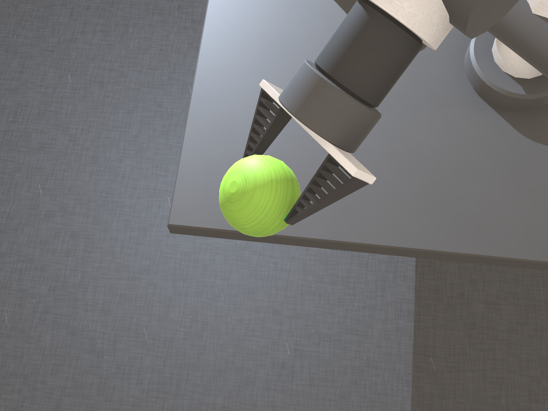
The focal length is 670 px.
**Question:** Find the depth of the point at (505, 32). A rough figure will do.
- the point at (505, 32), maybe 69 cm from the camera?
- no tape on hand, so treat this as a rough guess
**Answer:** Somewhere near 77 cm.

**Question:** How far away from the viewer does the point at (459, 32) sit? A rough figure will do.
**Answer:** Close to 90 cm.

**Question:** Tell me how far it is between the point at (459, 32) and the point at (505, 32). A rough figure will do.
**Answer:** 14 cm

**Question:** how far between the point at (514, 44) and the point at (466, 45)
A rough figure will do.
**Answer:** Straight line: 12 cm.

